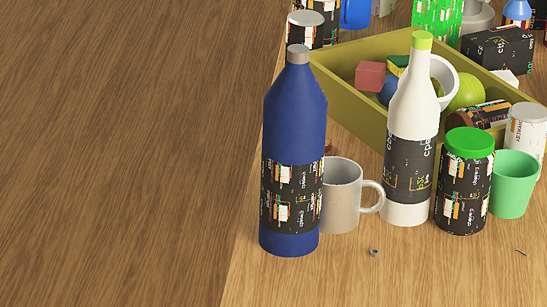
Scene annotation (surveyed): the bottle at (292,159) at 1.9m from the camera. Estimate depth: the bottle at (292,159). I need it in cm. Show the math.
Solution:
Distance from the camera = 190.0 cm (given)
No estimate is needed, so the answer is 190.0 cm.
